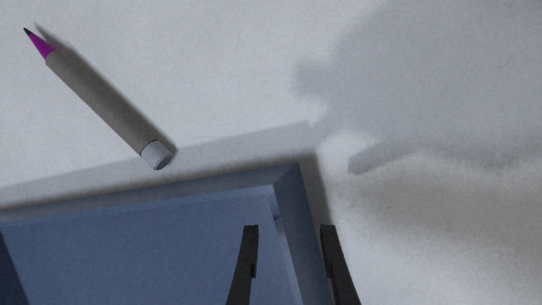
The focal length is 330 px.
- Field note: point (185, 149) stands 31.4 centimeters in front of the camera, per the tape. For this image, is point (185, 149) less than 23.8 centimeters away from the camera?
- no
